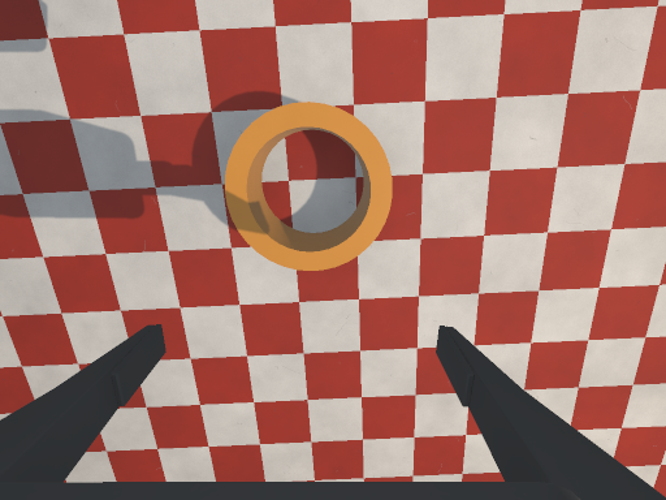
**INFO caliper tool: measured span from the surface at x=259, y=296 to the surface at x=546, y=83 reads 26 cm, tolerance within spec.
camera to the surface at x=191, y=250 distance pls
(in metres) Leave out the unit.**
0.265

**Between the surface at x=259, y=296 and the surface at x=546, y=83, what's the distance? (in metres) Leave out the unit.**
0.26

